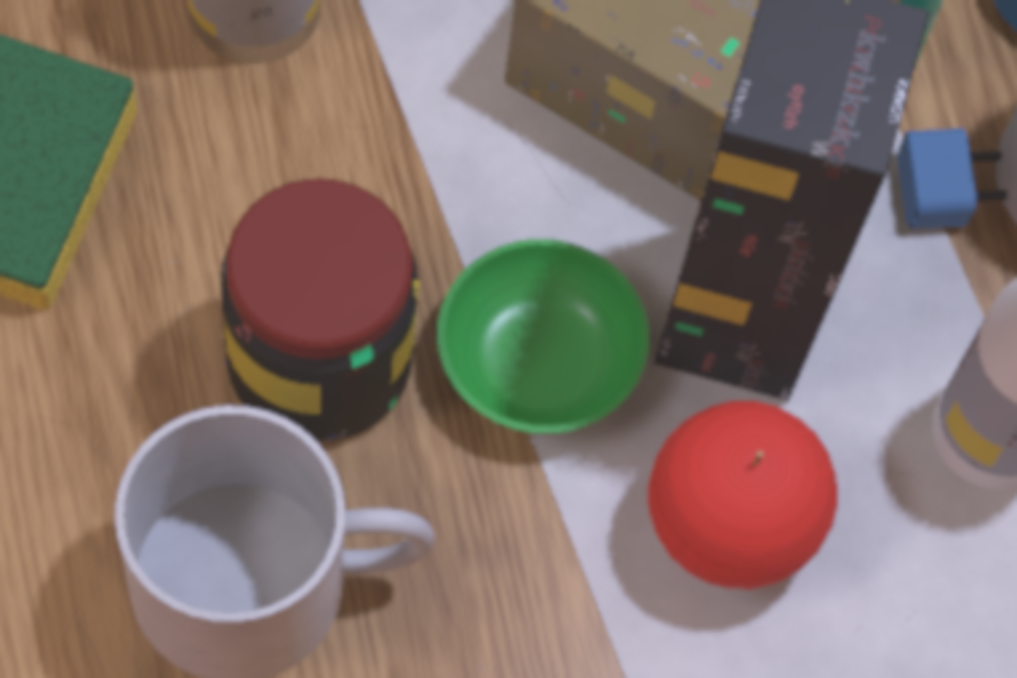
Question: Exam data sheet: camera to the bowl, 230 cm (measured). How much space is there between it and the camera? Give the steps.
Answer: Depth = 230.0 cm (given)
Answer: 230.0 cm
